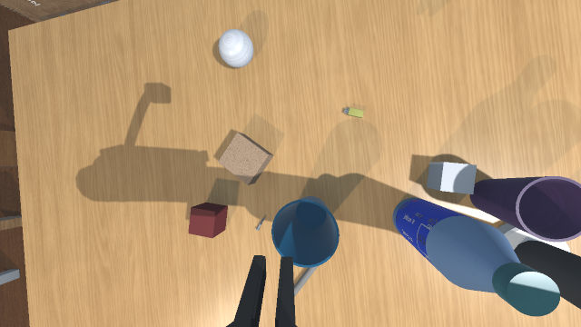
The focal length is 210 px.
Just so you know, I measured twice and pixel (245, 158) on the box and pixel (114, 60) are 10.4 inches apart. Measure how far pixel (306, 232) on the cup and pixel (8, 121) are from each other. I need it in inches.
59.3 inches
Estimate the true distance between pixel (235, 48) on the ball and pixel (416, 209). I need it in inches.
10.1 inches
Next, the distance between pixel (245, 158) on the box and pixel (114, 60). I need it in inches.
10.4 inches
